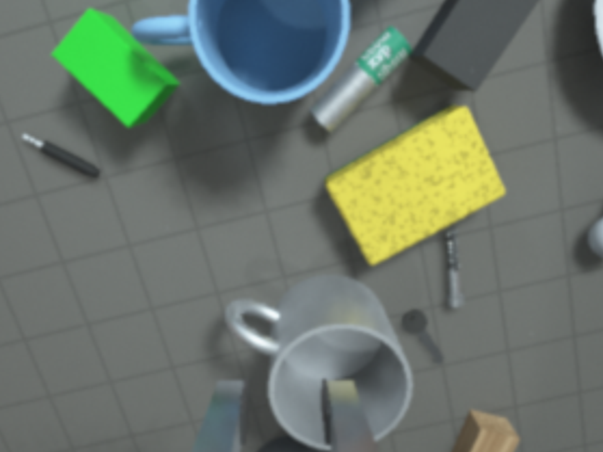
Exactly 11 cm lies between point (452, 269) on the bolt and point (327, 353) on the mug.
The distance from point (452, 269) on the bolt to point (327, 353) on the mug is 11 cm.
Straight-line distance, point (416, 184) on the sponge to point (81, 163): 21.9 cm.
